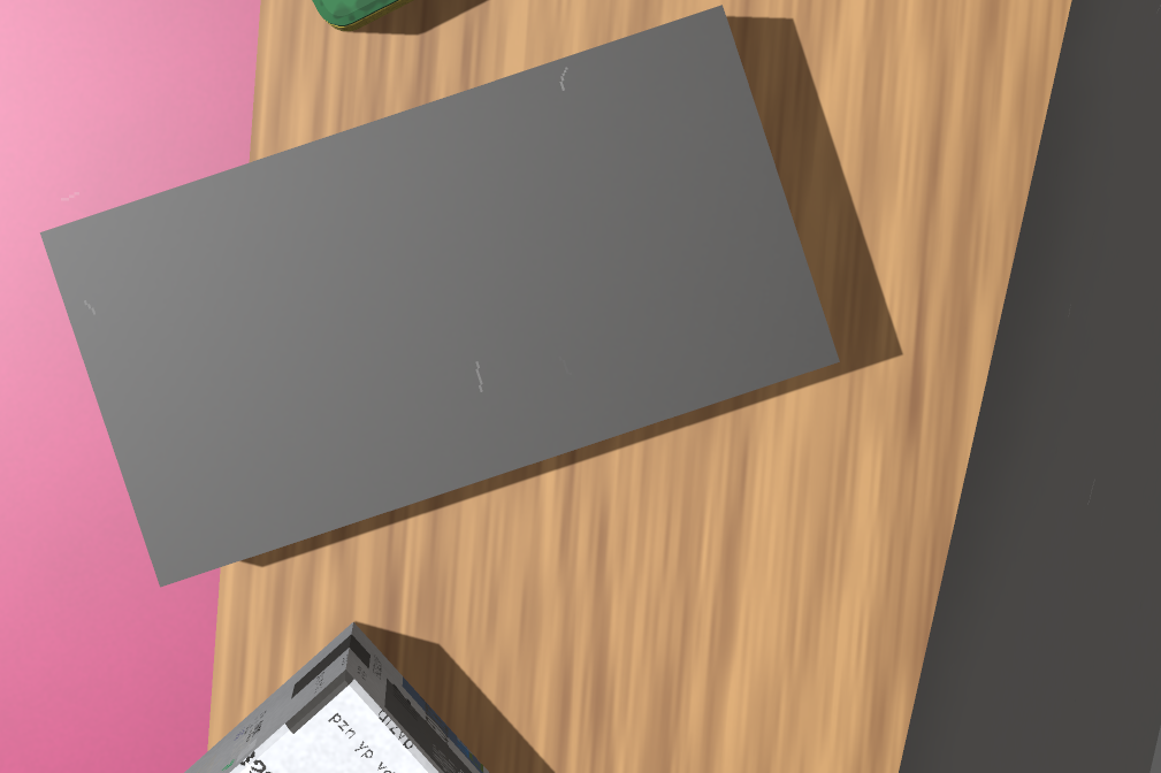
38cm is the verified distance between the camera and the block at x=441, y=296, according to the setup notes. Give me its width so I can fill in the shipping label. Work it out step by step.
Depth = 38.0 cm (given)
Edges: (381, 118), (499, 474)
Size in pixels = √((499 − 381)² + (474 − 118)²) = 375 px
Focal length ≈ 3360 px
Physical size = depth × size in pixels / focal length = 38.0 × 375 / 3360 = 4.2 cm
